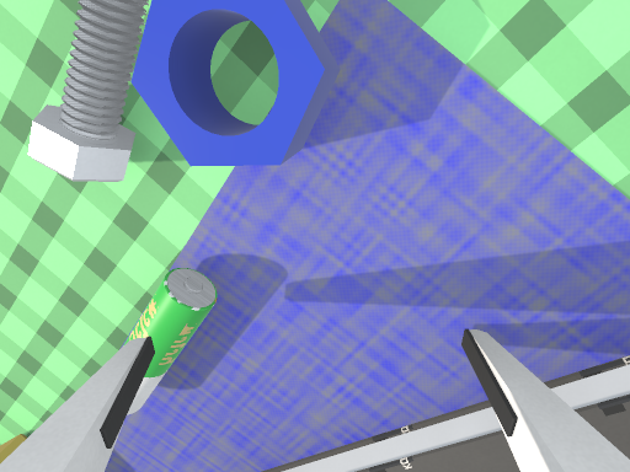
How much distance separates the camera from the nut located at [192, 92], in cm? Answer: 8.1 centimeters
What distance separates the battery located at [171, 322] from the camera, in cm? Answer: 10 centimeters
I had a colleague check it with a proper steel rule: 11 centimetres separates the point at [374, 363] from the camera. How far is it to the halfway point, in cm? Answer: 5.5 centimeters
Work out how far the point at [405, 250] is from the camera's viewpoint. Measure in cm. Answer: 9.6 centimeters
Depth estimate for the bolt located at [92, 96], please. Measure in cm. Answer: 8.4 centimeters
